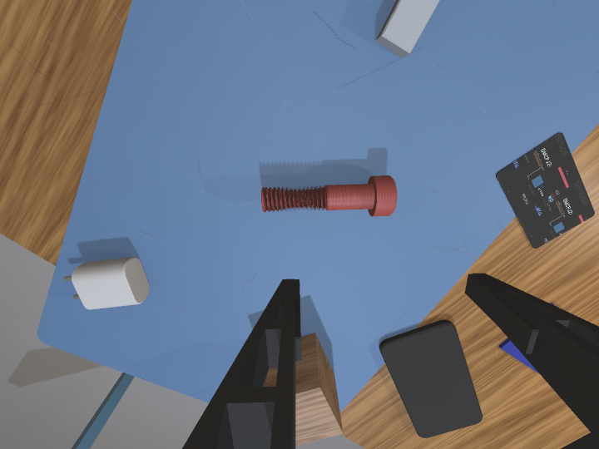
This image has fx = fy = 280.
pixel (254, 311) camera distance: 27.1 centimeters
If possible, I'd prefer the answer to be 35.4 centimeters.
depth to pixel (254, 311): 27.1 centimeters
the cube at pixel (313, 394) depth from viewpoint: 22.7 centimeters
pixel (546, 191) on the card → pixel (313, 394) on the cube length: 25.3 centimeters
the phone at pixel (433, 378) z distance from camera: 29.4 centimeters
